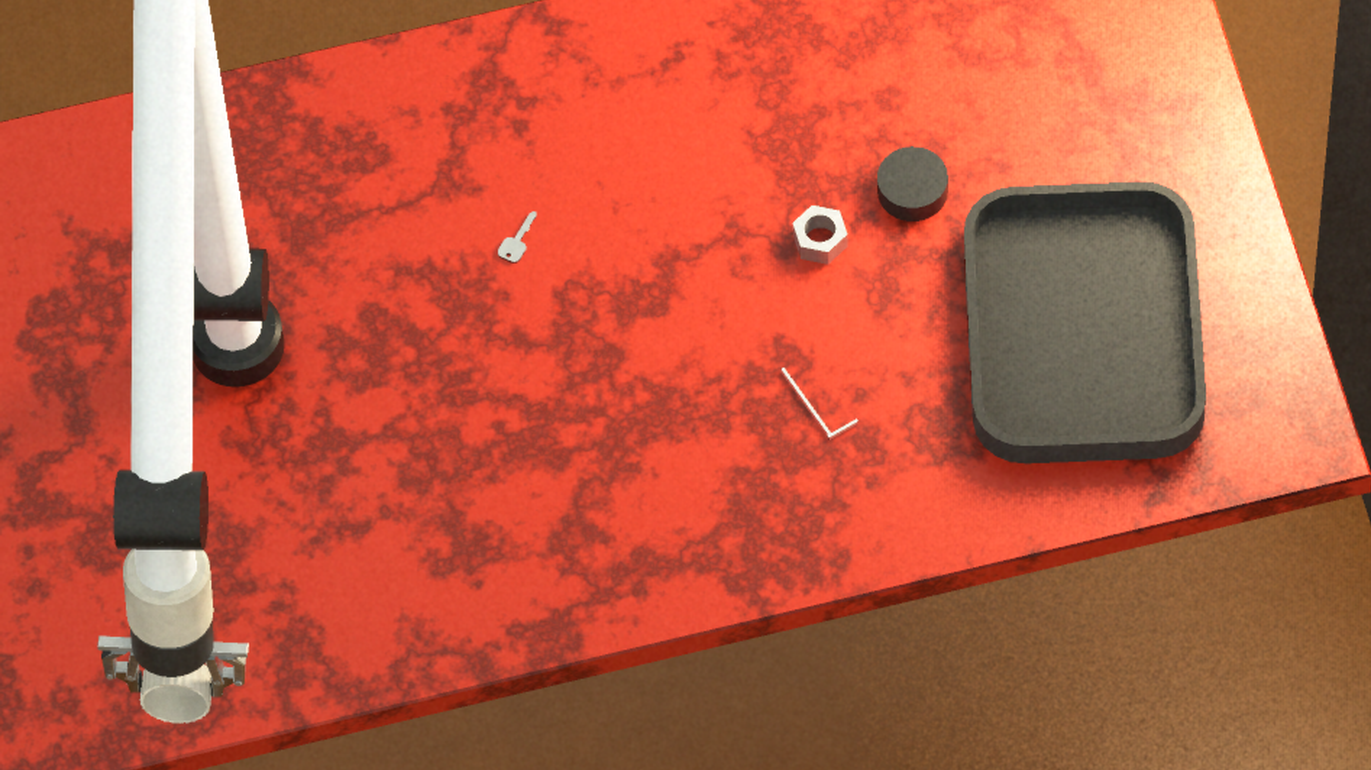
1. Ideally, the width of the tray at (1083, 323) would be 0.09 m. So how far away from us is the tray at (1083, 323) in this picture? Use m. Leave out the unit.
5.47
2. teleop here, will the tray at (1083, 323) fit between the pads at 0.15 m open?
no
